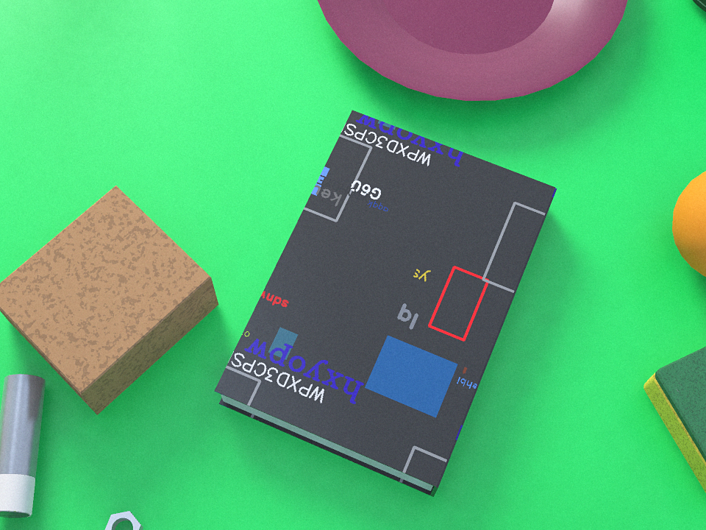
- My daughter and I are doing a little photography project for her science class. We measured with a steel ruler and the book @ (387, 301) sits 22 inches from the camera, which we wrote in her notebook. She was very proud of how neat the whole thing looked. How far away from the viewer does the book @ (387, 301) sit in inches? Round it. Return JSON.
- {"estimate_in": 22}
